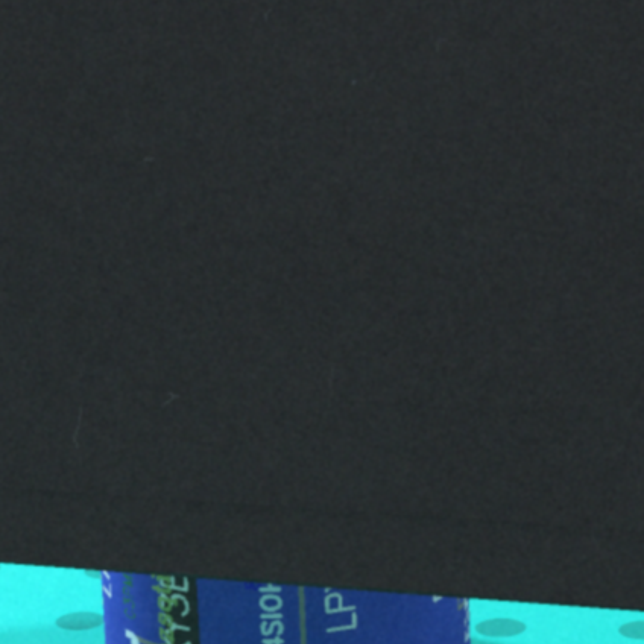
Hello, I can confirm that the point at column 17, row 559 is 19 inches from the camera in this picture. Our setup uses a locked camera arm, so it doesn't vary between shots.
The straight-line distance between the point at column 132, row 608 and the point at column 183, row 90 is 9.4 inches.
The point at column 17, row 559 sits 19 inches from the camera.
